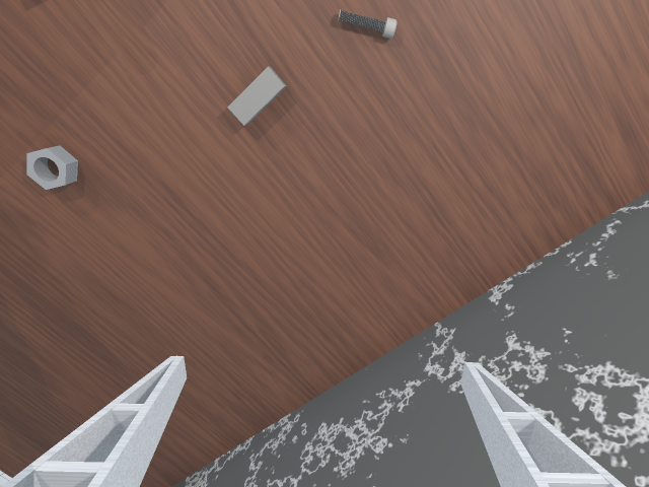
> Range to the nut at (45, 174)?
Maybe 40.1cm.
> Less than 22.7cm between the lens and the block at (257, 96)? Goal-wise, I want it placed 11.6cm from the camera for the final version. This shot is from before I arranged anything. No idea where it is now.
No
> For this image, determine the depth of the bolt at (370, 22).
That's 34.6cm.
